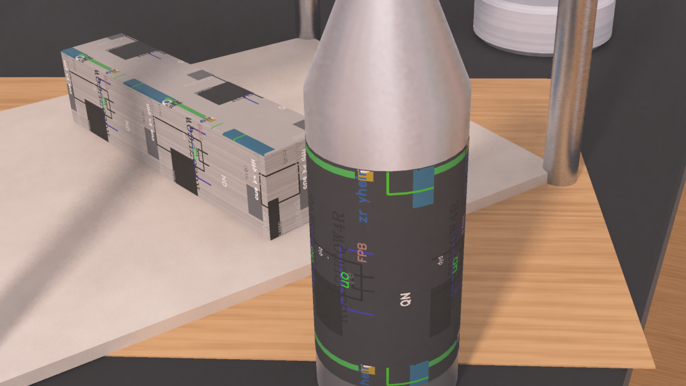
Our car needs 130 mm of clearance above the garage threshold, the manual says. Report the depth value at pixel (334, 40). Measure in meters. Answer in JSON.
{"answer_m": 0.275}
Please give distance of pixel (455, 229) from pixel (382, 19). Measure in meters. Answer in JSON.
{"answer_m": 0.075}
